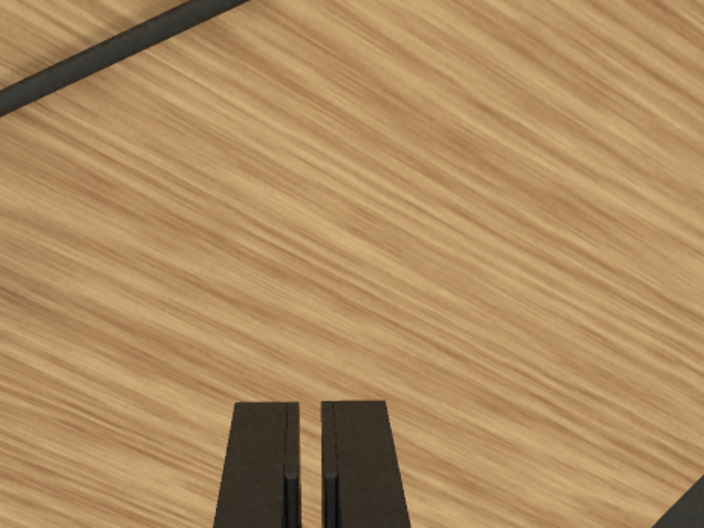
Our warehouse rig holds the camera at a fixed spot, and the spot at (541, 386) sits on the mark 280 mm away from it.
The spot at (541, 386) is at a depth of 280 mm.
